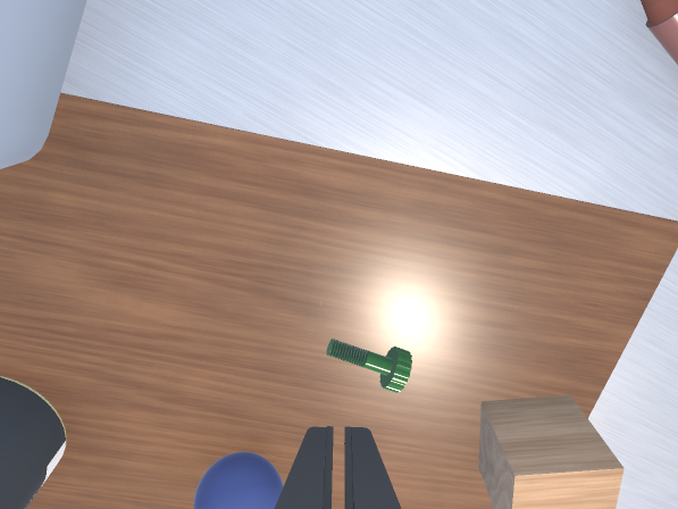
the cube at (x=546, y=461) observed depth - 18.8 cm.
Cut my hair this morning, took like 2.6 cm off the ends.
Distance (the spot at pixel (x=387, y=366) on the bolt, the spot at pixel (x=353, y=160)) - 9.1 cm.
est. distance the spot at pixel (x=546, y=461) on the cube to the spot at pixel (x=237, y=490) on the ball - 13.3 cm.
